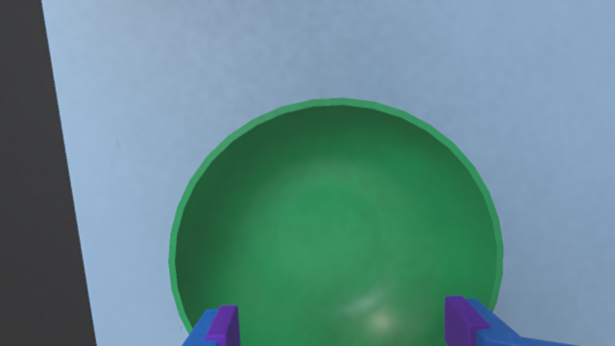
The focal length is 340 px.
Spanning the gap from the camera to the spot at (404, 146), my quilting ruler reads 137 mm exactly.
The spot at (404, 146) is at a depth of 137 mm.
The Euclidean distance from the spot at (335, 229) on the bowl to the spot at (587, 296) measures 128 mm.
